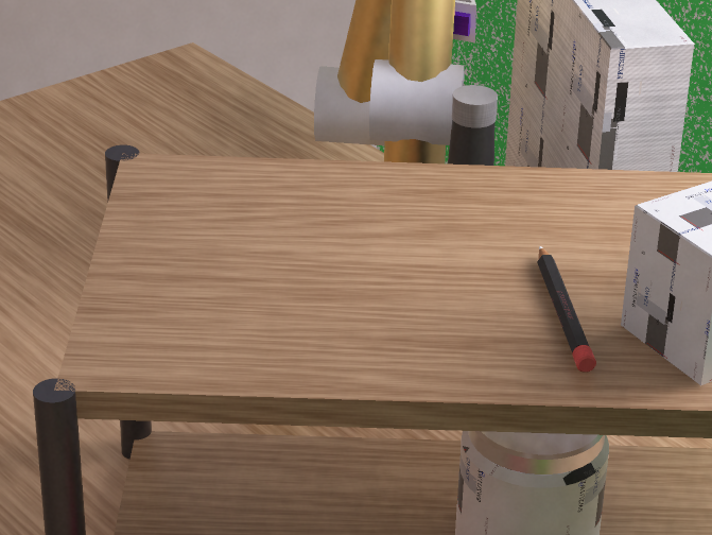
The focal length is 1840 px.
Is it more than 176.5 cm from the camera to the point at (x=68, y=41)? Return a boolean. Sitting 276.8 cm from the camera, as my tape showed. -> True
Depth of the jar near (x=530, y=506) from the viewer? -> Approximately 79 cm
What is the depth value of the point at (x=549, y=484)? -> Approximately 78.5 cm
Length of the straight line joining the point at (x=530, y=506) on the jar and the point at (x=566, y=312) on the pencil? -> Approximately 11.3 cm
